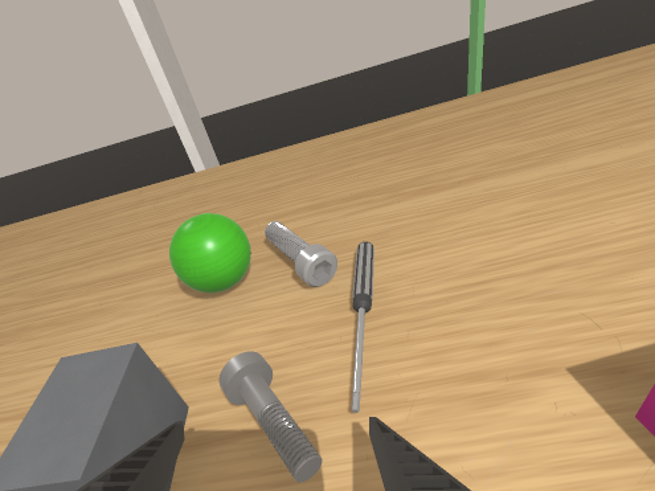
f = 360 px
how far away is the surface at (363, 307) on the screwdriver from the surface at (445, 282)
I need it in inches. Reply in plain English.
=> Roughly 2.5 in.
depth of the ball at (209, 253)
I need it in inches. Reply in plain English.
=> Approximately 10.4 in.
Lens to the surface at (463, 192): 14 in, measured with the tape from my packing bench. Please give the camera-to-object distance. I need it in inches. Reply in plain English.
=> You said it's 14 in.
